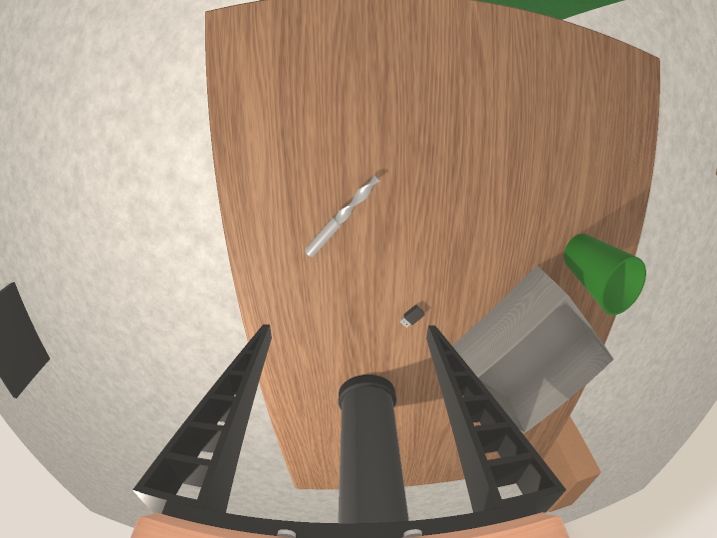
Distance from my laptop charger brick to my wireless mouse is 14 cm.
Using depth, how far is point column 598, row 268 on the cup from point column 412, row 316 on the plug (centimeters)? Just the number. 24.3
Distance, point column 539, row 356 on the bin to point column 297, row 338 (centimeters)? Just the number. 38.4
